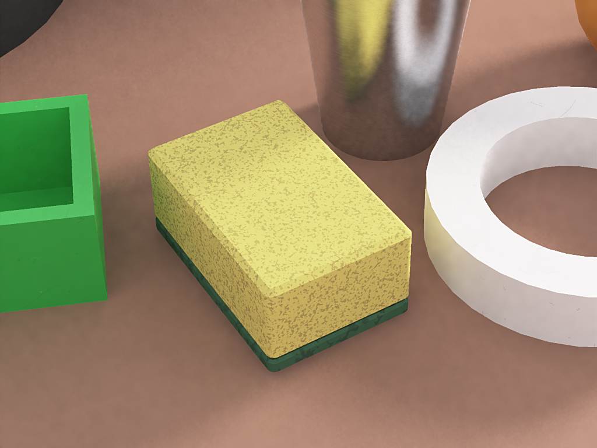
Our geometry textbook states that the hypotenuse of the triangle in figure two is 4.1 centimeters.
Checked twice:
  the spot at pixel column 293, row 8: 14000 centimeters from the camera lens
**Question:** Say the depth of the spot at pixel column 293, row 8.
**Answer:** 14000 centimeters can't be right. It looks like about 62.7 centimeters.

